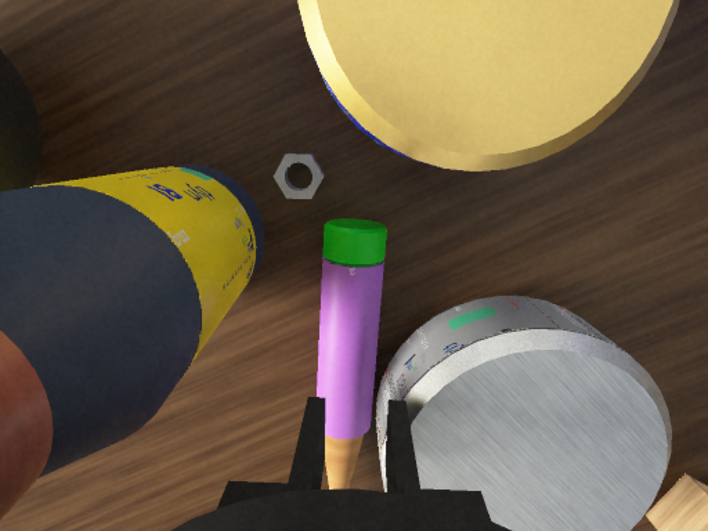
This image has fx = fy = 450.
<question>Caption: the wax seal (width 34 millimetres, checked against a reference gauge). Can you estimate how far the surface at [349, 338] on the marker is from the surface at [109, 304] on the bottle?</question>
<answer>Roughly 81 millimetres in a straight line.</answer>
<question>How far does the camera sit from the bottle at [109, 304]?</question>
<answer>Close to 60 millimetres.</answer>
